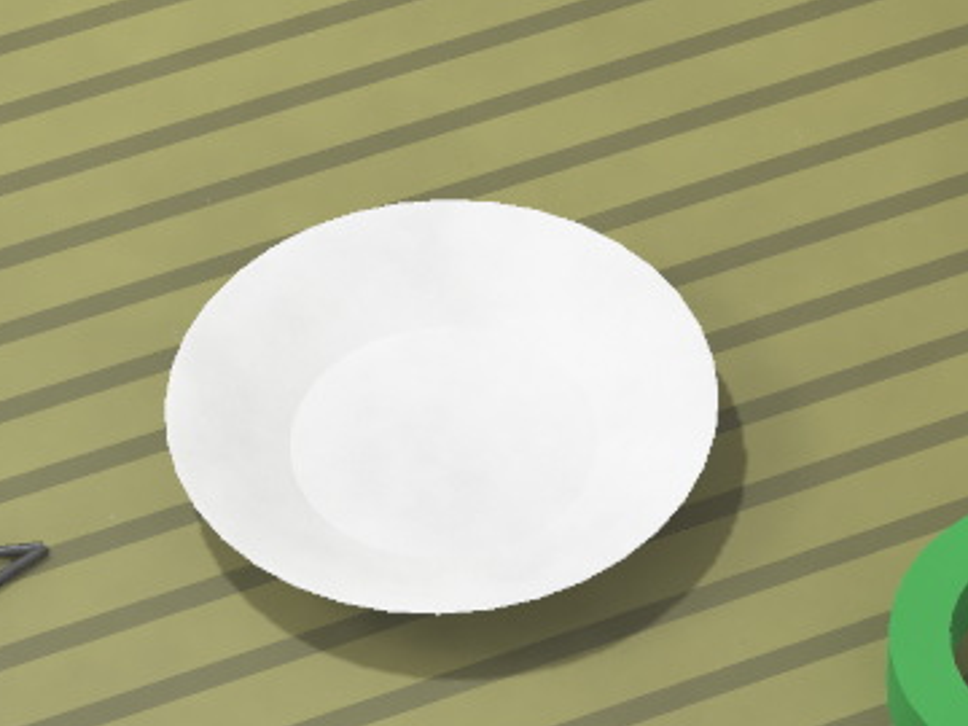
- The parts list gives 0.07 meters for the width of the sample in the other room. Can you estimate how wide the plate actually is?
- 0.16 meters
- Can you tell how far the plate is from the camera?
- 1.43 meters
